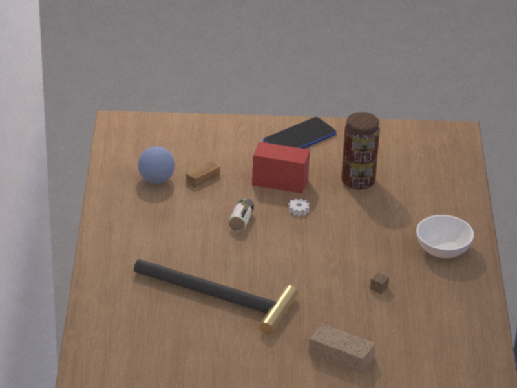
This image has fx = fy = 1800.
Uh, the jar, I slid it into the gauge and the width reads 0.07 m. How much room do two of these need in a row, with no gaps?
0.14 m.

